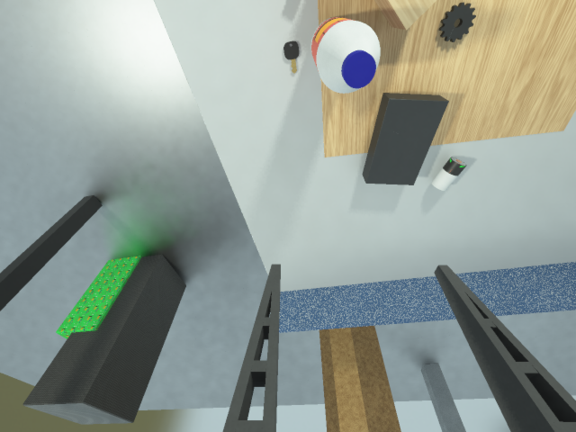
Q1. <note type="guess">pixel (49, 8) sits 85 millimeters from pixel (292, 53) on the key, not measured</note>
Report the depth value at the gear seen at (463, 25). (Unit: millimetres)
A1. 366

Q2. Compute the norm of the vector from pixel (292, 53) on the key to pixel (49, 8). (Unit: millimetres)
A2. 1023

